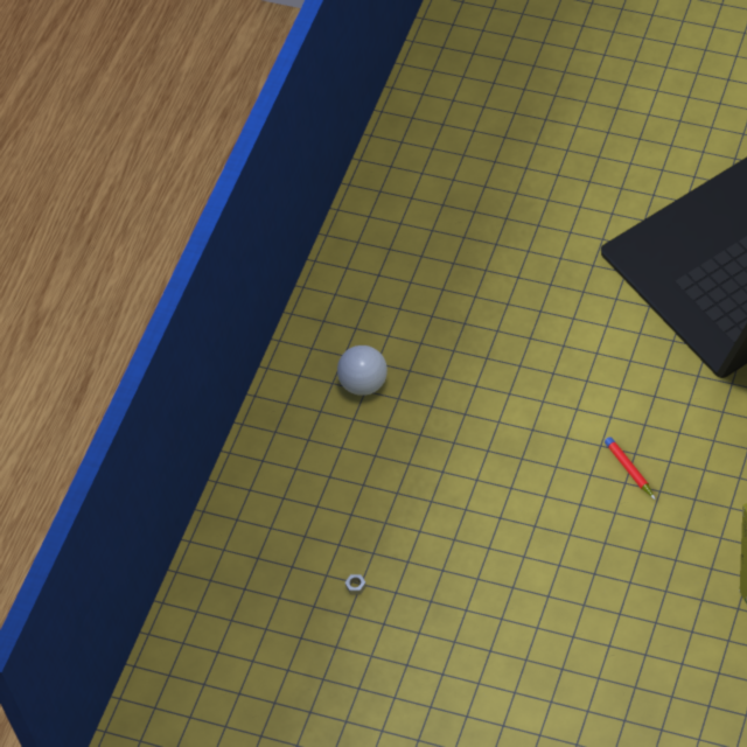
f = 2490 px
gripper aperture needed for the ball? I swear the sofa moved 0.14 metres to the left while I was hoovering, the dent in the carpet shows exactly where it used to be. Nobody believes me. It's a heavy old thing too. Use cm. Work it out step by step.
Depth ≈ 280.9 cm
Endpoints: (337, 370), (386, 370)
Span in pixels = 386 − 337 = 49 px
True span = depth × span in pixels ÷ focal length = 280.9 × 49 ÷ 2490 = 5.5 cm
